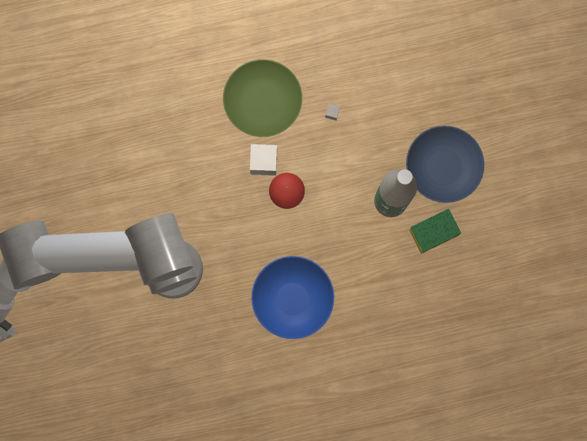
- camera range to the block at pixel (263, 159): 2.45 meters
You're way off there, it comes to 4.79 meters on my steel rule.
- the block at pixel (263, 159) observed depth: 4.79 meters
